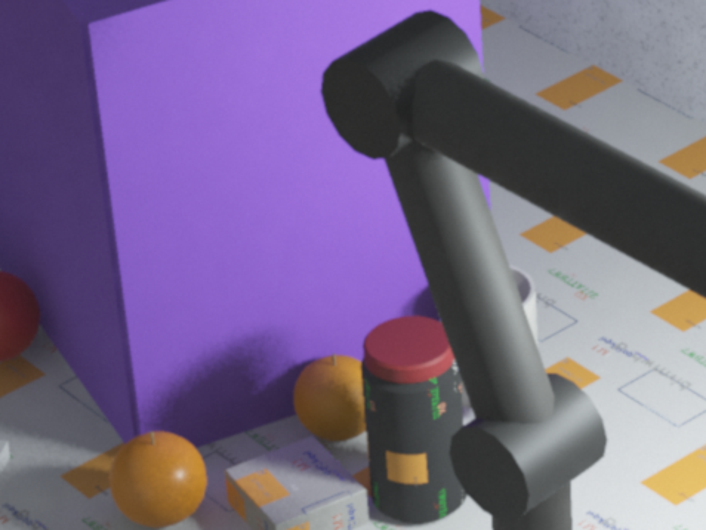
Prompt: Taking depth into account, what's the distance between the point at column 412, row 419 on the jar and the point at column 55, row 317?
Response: around 0.37 m

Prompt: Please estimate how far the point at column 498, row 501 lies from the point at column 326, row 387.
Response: around 0.3 m

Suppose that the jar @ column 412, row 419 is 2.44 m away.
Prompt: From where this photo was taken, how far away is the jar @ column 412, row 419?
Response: 2.44 m

